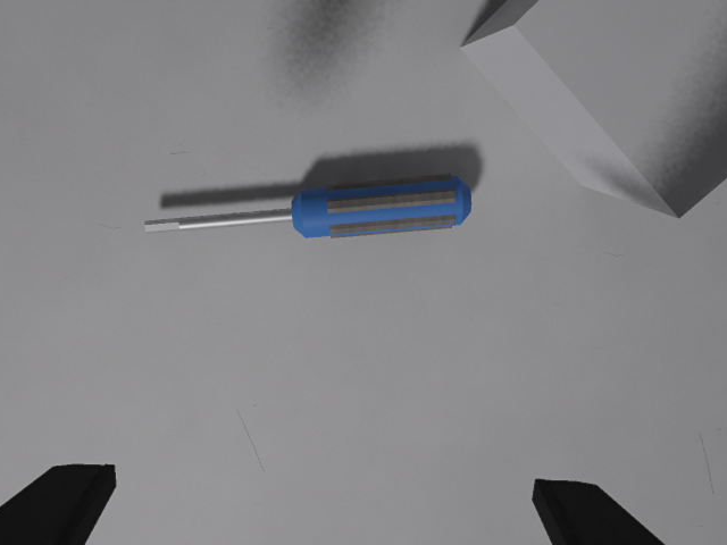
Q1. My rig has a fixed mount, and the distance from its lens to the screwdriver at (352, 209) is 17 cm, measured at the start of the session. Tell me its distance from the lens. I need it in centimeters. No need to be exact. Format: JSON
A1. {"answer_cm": 17}

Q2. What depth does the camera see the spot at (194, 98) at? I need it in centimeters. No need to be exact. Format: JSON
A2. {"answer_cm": 17}

